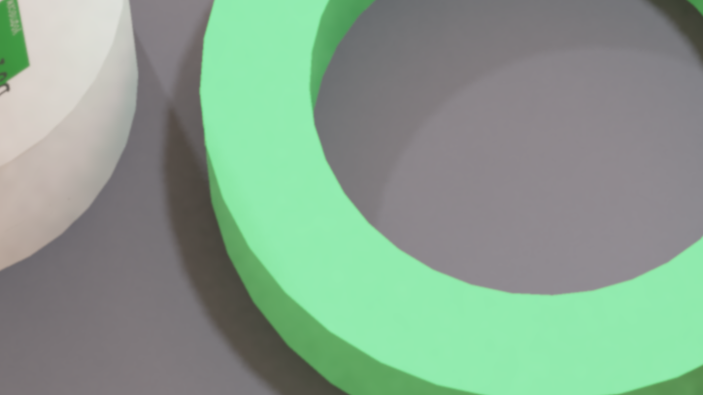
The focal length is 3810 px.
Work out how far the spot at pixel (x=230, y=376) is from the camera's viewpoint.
~0.632 m
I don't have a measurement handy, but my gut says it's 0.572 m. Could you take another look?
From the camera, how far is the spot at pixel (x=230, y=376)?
~0.632 m
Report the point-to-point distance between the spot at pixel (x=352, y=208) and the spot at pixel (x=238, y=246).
~0.022 m
